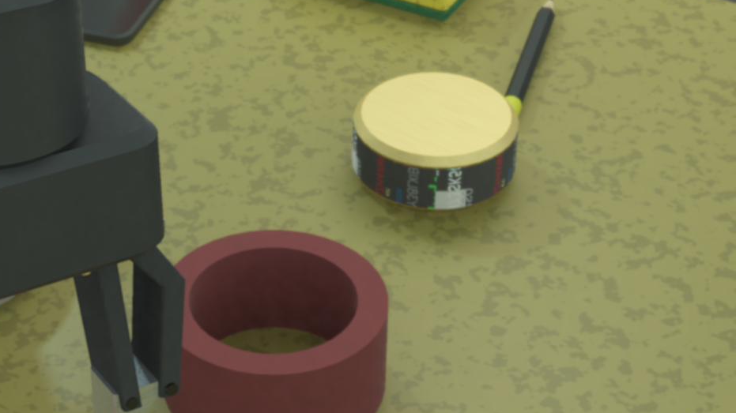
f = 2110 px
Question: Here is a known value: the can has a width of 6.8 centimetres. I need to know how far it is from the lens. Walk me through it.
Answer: True size: about 6.8 cm, as given
Opposite edges: (352, 136), (516, 148)
Size in pixels = sqrt((516 - 352)^2 + (148 - 136)^2) = 164 px
Depth = focal length * true size / size in pixels = 2110 * 6.8 / 164 = 87.5 cm
